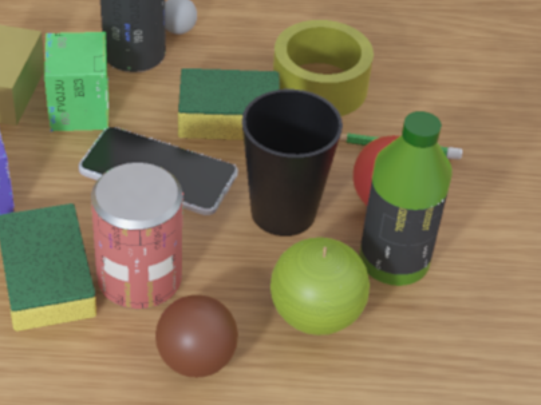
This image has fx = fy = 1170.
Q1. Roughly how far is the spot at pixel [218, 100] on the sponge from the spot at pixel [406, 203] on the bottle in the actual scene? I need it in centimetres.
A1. 25.5cm

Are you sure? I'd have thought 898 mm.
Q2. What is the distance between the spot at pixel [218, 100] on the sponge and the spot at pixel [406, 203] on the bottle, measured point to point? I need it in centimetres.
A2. 25.5cm

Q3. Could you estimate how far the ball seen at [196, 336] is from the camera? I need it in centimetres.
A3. 90.4cm

